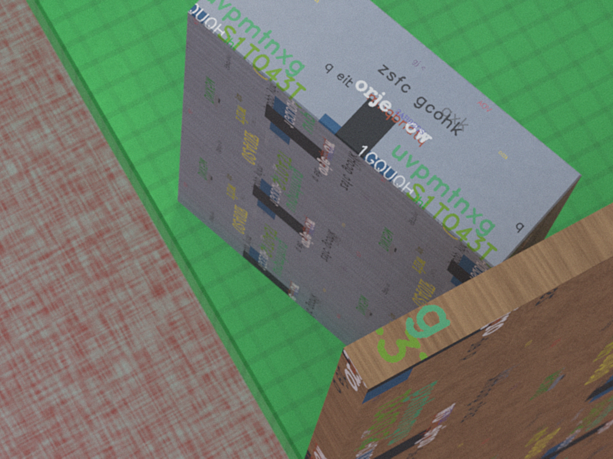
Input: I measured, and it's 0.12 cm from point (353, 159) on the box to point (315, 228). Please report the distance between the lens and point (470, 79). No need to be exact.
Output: About 1.23 meters.
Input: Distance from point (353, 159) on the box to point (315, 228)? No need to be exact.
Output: I think there's been a mix-up: it looks like 0.12 meters, not 0.12 cm.
